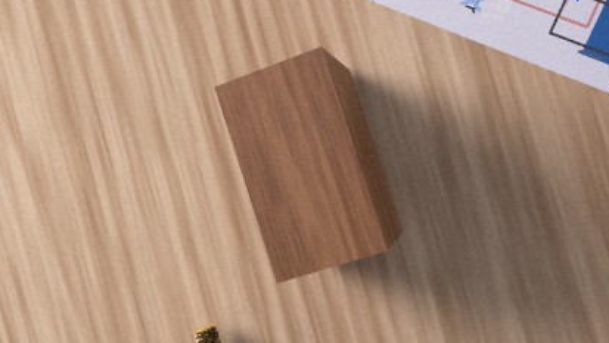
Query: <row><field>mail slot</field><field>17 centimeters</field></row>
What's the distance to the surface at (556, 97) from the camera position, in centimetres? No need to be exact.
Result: 20 centimeters
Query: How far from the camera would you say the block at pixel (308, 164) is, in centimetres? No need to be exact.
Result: 17 centimeters
